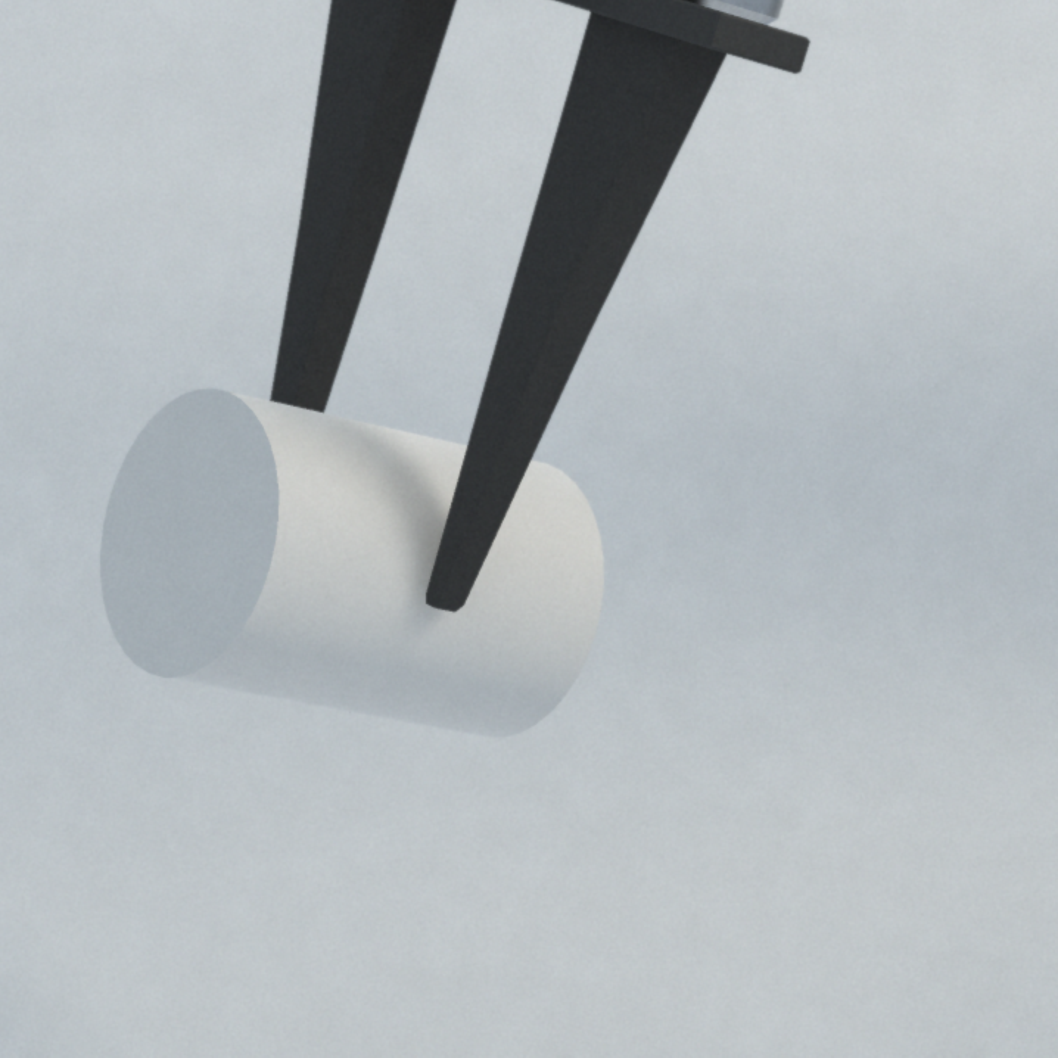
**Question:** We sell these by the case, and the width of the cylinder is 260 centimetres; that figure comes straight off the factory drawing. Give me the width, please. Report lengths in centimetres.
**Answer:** Roughly 4.7 centimetres. The 260 centimetres figure must have the wrong number or unit.

